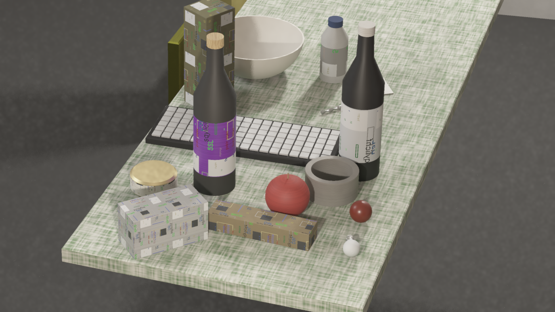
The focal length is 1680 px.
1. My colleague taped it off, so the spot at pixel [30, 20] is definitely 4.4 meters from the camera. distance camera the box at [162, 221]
2.28 meters.
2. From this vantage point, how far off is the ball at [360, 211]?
2.36 meters.
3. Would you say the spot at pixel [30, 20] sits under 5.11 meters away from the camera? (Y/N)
Y.
